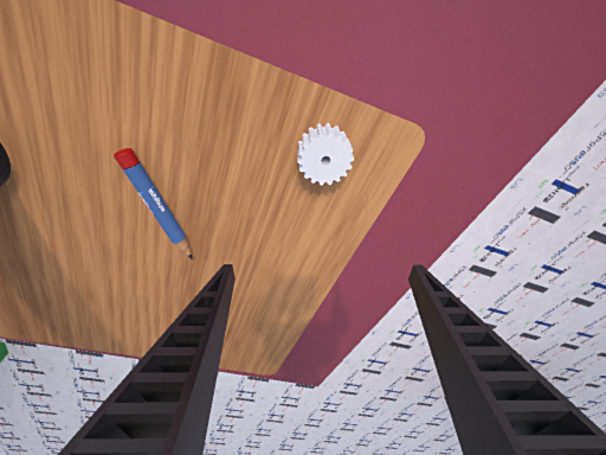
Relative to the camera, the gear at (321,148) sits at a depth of 239mm.
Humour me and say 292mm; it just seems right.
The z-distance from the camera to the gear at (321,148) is 239mm.
